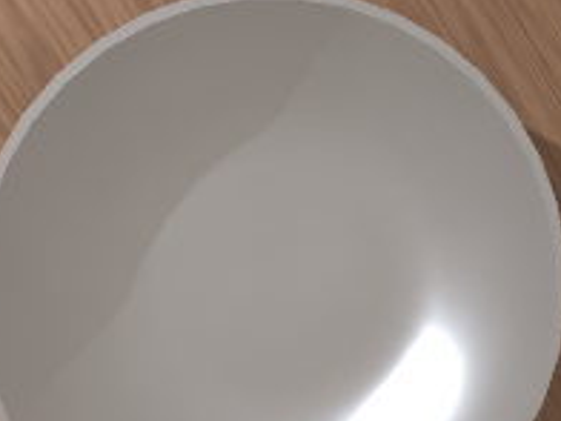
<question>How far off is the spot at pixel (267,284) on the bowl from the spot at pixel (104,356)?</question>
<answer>Roughly 48 millimeters</answer>
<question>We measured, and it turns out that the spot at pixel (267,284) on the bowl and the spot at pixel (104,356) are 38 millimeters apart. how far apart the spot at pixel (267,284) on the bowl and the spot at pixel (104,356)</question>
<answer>38 millimeters</answer>
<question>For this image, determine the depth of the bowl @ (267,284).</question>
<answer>Roughly 253 millimeters</answer>
